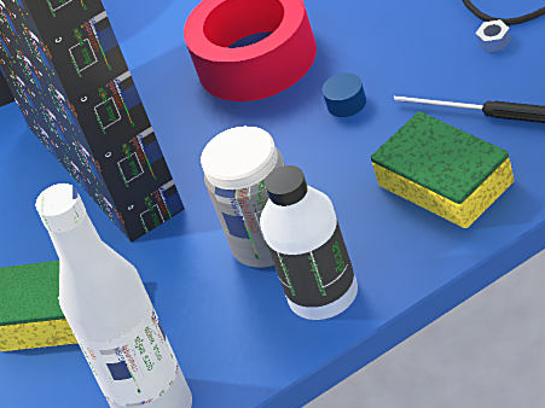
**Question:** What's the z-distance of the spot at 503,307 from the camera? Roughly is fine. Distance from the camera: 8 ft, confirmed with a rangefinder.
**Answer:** 8 ft.

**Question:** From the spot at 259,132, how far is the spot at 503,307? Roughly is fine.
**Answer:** 4 ft.

